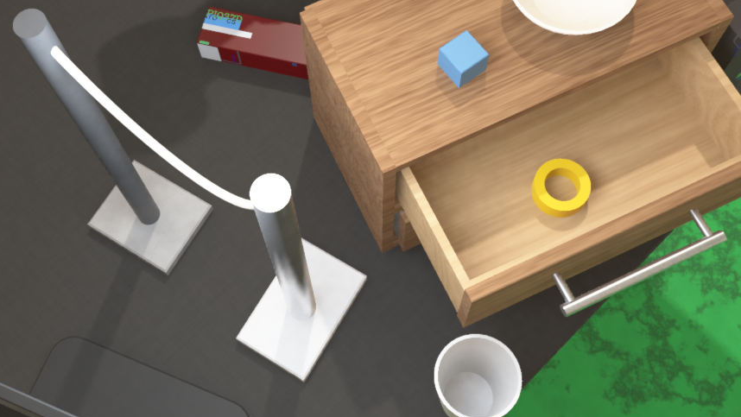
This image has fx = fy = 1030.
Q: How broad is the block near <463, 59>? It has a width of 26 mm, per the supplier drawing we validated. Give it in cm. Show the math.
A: True size: about 2.6 cm (your figure)
Answer: 2.6 cm
